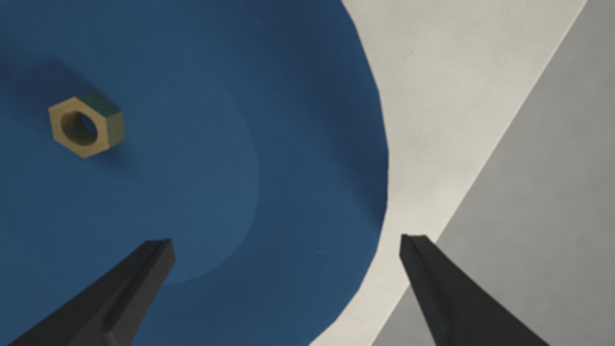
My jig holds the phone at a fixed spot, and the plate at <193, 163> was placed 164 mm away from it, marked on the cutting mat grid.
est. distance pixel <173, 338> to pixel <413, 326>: 1694 mm
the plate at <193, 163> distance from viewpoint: 164 mm
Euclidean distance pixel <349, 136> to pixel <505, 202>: 1418 mm
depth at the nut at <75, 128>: 153 mm
